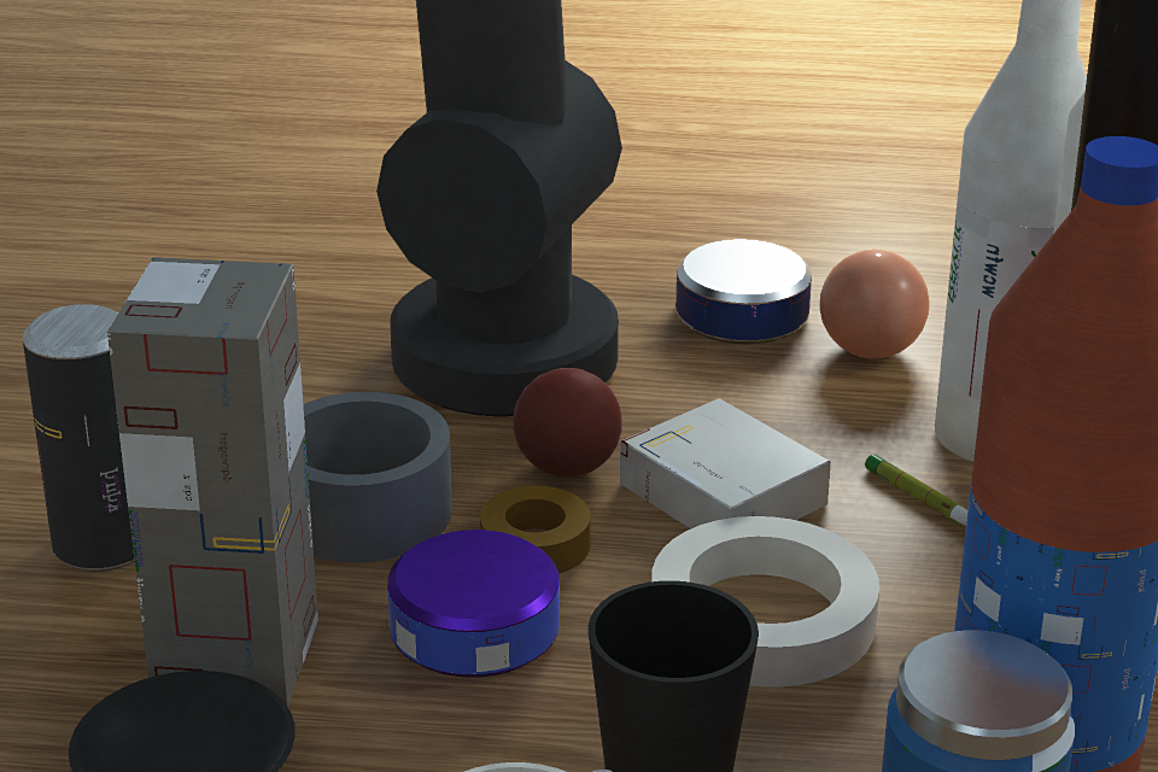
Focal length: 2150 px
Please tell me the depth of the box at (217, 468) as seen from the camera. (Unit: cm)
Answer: 95.6
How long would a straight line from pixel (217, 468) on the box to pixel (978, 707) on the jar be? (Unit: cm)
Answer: 35
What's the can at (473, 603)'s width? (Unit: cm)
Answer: 8.3
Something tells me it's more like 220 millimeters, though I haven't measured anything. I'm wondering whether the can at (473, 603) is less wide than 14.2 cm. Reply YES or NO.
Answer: YES
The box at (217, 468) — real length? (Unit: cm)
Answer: 19.5
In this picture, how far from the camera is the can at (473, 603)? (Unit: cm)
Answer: 103.8
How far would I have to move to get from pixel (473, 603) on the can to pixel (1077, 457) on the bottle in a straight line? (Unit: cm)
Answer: 32.3
